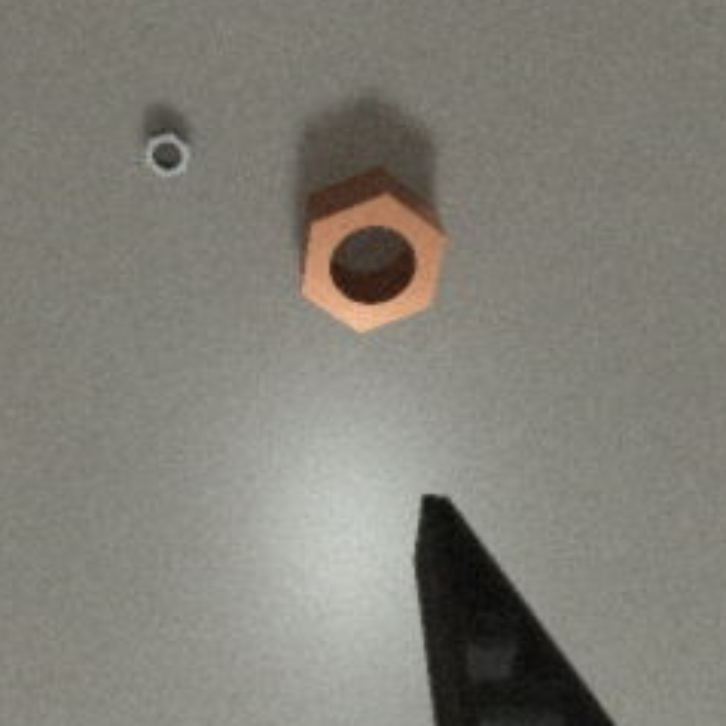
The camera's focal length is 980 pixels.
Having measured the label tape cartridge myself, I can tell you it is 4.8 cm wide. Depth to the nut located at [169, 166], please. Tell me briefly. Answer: Relative to the camera, the nut located at [169, 166] sits at a depth of 23.2 cm.
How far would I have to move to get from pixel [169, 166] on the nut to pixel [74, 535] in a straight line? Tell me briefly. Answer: The vector from pixel [169, 166] on the nut to pixel [74, 535] has a length of 12.5 cm.
